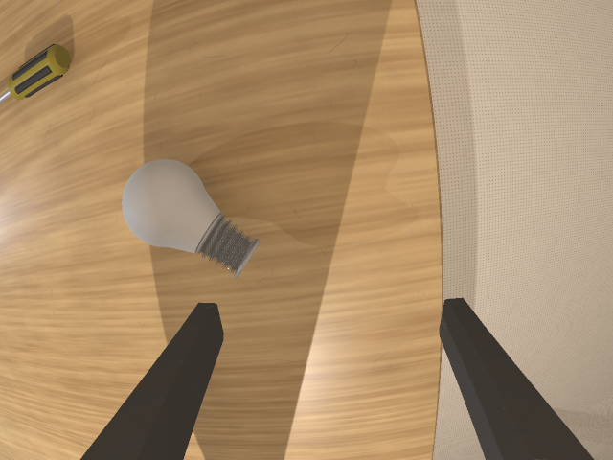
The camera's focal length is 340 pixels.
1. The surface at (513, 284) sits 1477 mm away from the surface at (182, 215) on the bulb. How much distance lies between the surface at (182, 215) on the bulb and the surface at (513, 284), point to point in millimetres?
1477 mm
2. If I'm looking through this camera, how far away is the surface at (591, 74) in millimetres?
921 mm
